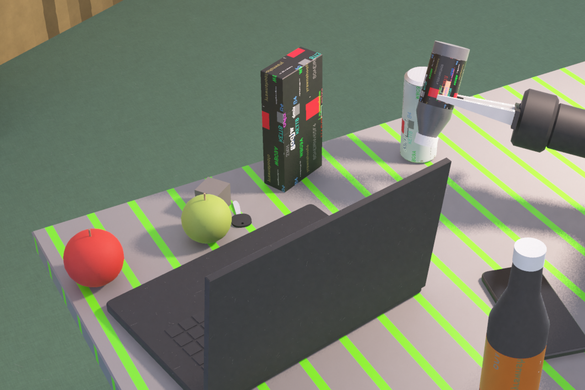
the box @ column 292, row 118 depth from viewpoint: 140 cm
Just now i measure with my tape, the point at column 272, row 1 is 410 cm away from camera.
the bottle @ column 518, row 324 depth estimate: 100 cm
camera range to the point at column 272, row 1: 410 cm
